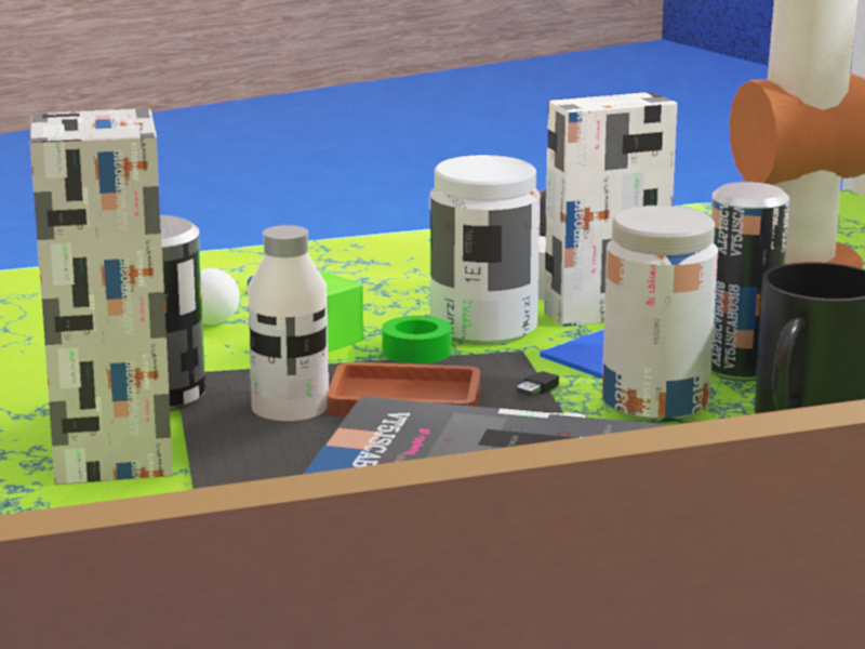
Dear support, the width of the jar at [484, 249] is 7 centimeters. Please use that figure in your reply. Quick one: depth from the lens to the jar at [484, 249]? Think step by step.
True size ≈ 7.0 cm, as given
Edges: (430, 250), (537, 250)
Apparent size = 537 - 430 = 107 px
Focal length ≈ 1900 px
Distance from the camera = focal length * true size / apparent size = 1900 * 7.0 / 107 = 124.3 cm
